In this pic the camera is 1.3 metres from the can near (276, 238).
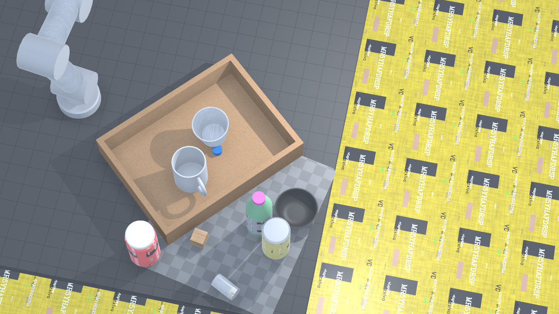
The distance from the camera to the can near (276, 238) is 1.3 metres.
